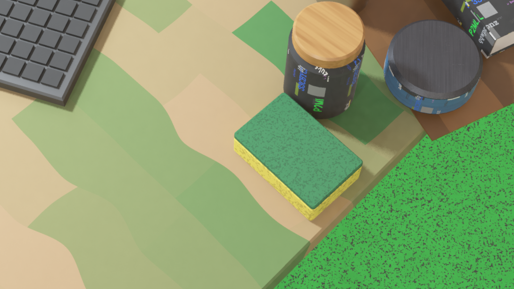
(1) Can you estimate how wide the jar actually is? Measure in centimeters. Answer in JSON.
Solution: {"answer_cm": 6.3}
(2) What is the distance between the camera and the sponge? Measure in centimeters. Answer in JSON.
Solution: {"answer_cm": 80.9}
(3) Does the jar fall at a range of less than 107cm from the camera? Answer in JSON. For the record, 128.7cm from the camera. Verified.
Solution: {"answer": false}
